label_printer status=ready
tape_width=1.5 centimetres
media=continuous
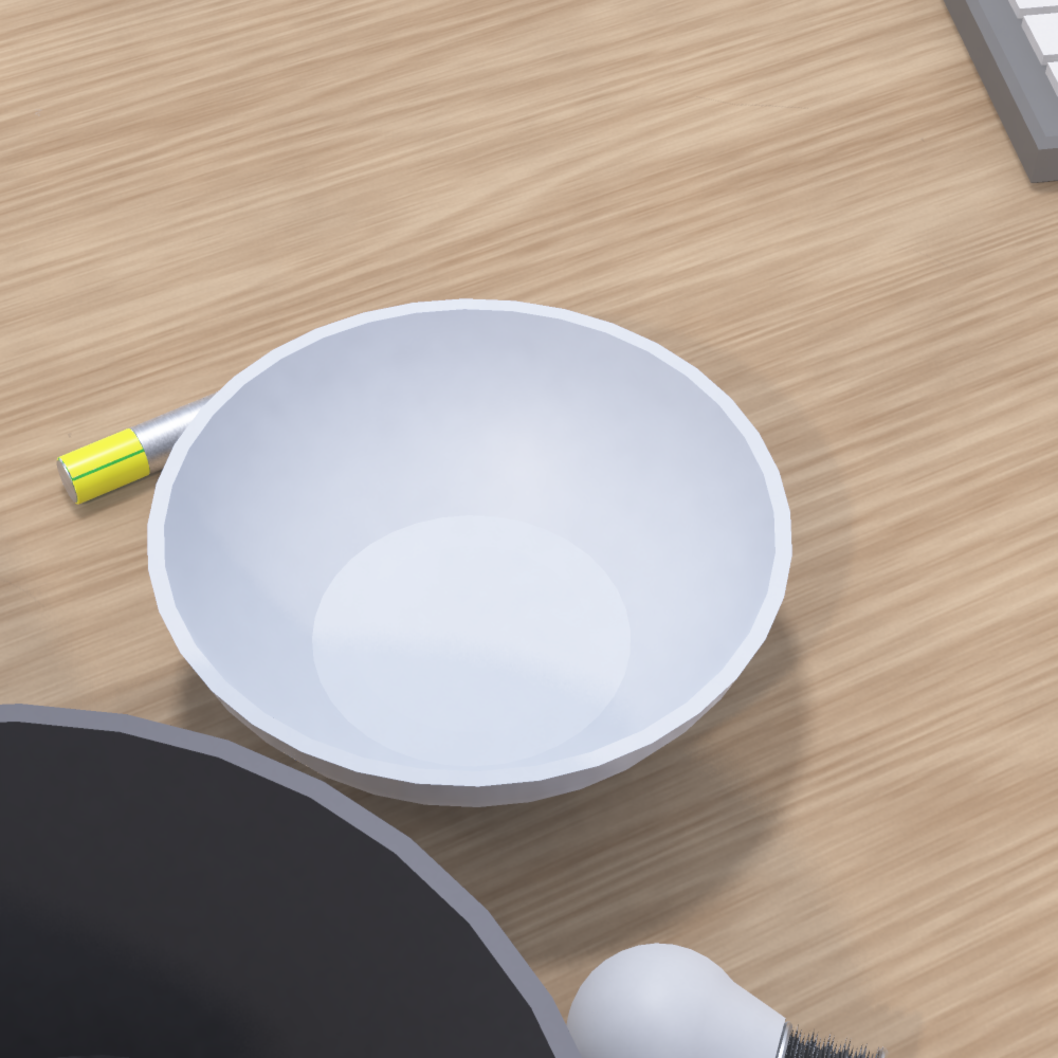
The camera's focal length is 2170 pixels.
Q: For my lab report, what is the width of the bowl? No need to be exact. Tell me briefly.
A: The bowl has a width of 12 centimetres.
